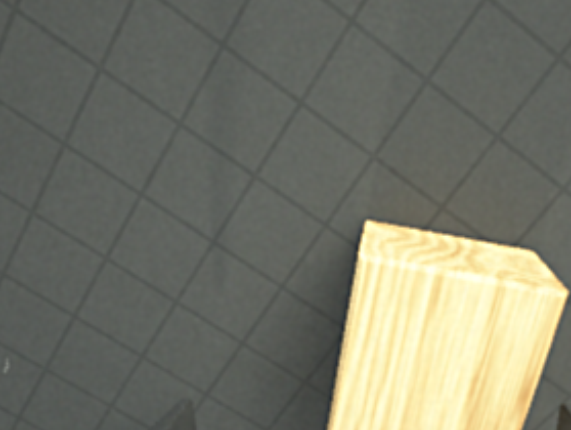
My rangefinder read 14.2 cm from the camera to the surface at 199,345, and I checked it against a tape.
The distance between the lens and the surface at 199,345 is 14.2 cm.
